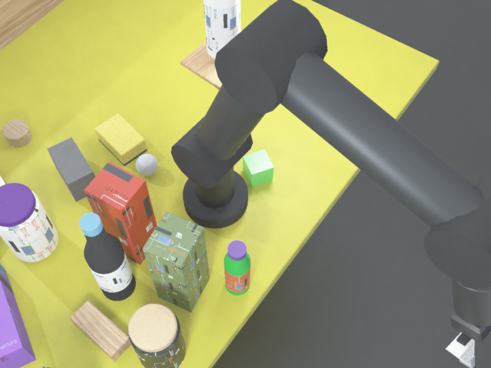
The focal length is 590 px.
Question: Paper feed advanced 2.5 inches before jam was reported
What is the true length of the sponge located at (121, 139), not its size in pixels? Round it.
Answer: about 4 inches

